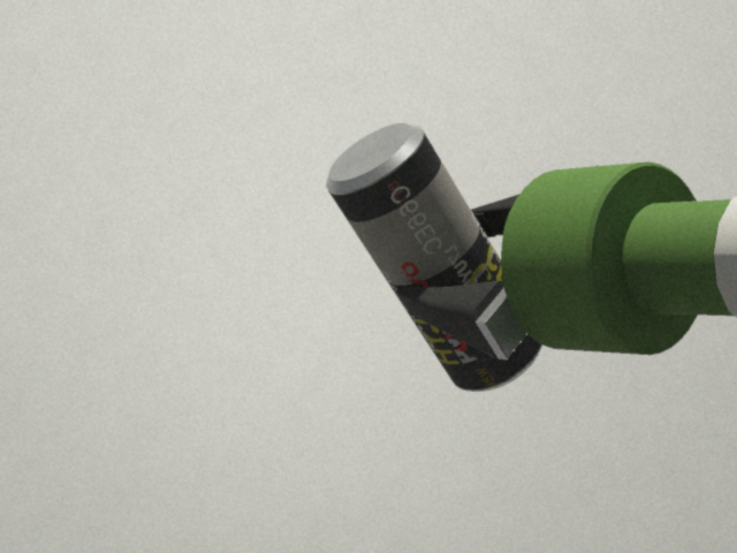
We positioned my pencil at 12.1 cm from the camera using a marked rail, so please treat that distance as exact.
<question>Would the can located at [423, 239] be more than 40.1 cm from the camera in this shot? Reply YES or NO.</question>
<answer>YES</answer>
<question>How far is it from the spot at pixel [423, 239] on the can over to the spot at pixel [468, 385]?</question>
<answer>8.8 cm</answer>
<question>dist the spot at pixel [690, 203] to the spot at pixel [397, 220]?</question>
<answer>14.1 cm</answer>
